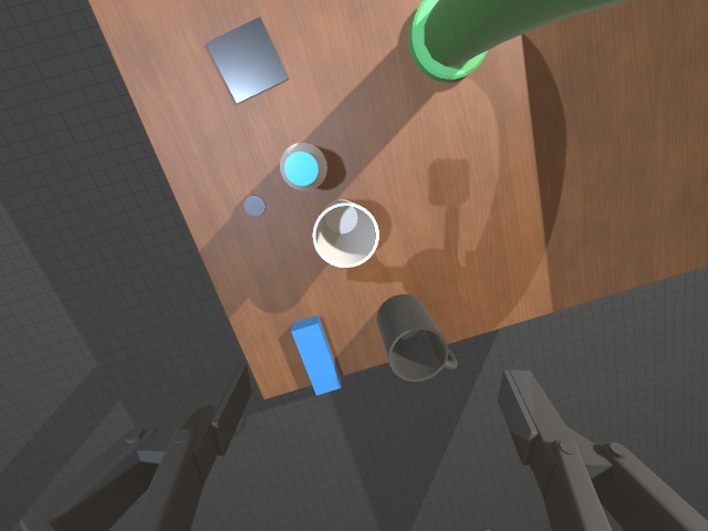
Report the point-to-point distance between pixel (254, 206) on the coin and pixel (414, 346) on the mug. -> Somewhere around 276 mm.
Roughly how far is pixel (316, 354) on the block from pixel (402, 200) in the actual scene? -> roughly 231 mm
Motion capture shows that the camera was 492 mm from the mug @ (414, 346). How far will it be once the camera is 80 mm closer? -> It works out to 412 mm.
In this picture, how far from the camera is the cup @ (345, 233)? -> 463 mm from the camera.
